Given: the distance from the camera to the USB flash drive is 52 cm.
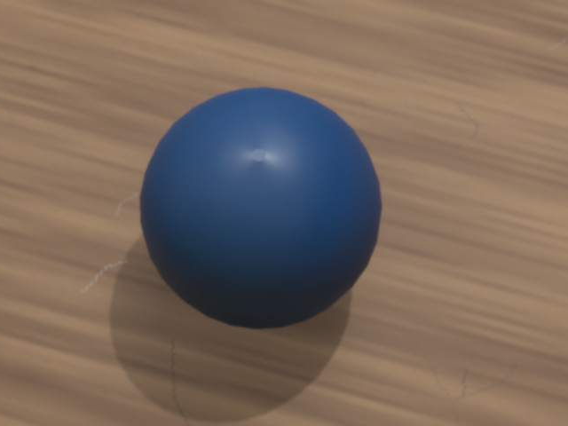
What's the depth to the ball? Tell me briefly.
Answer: Somewhere near 32 cm.
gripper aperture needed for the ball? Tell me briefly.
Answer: 5 cm wide.
